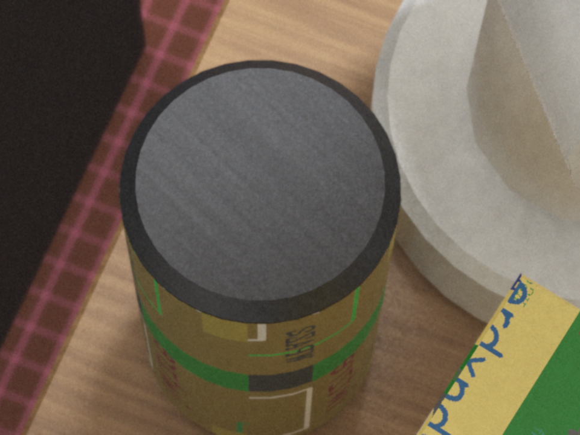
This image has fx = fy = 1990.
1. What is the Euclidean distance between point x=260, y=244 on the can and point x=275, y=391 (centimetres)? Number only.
6.6
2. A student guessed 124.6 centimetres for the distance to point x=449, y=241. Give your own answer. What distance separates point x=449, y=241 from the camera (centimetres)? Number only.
54.9
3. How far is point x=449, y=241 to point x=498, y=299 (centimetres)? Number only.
2.1
